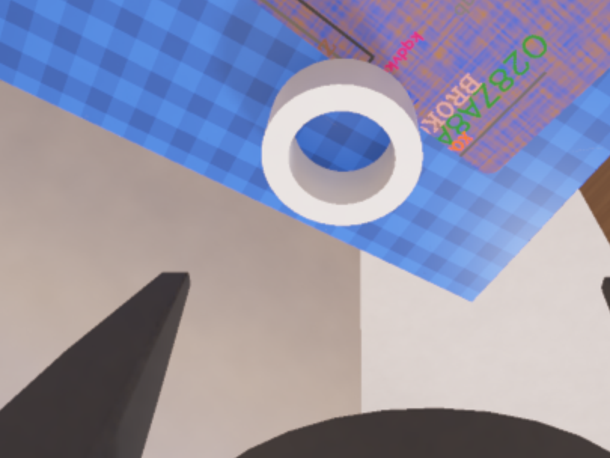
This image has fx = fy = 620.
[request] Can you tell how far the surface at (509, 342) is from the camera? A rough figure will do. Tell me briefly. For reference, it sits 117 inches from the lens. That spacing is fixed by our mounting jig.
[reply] The stated value is 117 inches.
